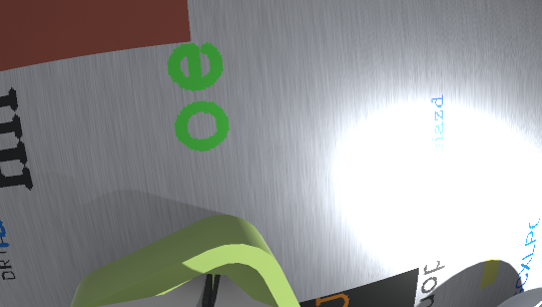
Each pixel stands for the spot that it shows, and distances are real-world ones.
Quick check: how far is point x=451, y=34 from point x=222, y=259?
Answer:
Roughly 5.8 inches.
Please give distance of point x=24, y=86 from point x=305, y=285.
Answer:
Roughly 5.9 inches.
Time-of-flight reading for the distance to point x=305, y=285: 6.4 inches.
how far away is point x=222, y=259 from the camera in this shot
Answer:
Roughly 4.7 inches.
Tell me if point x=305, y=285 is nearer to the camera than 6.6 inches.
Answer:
Yes.
